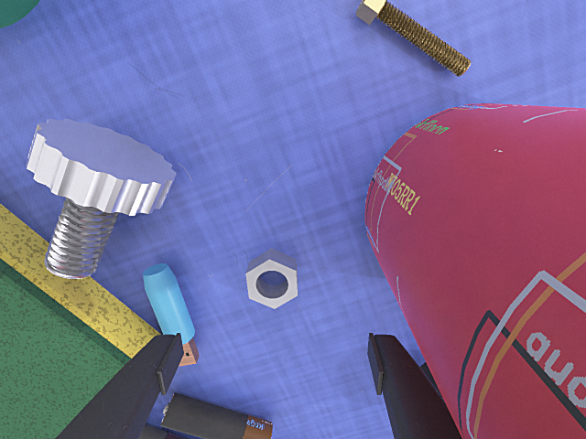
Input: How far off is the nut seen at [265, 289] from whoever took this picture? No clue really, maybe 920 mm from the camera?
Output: 138 mm.
